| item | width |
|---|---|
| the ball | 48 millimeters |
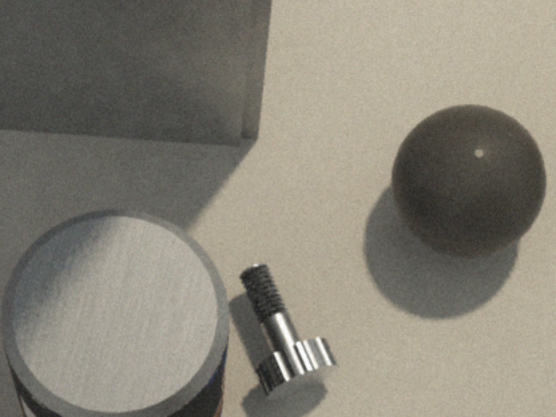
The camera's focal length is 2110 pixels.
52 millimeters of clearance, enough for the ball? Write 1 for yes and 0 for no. 1
